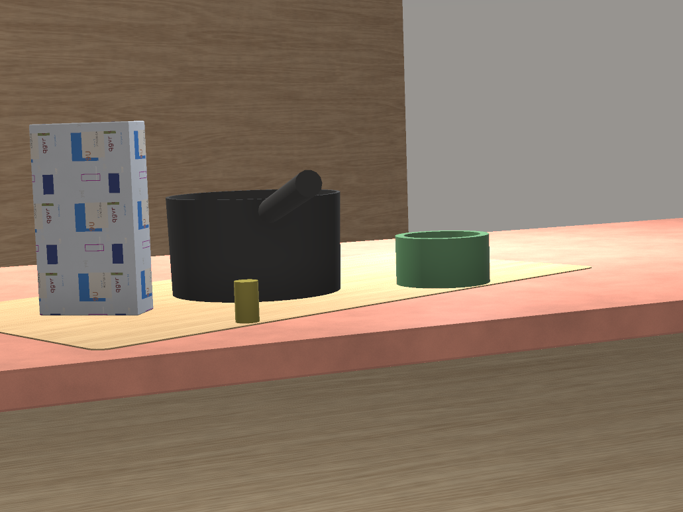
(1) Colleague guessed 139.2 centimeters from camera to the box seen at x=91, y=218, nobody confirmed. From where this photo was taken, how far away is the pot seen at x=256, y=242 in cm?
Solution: ~119.4 centimeters
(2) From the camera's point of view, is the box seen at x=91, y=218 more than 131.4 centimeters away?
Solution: no
